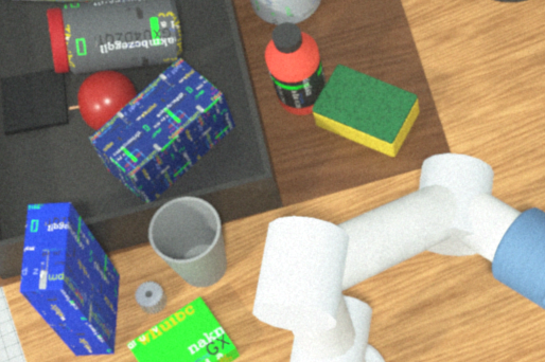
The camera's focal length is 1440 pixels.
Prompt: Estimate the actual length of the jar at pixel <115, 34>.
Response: 0.13 m

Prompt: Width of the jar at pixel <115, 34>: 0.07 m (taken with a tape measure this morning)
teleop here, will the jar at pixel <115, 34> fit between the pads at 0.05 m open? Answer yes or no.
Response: no

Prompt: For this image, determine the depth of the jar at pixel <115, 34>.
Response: 1.46 m

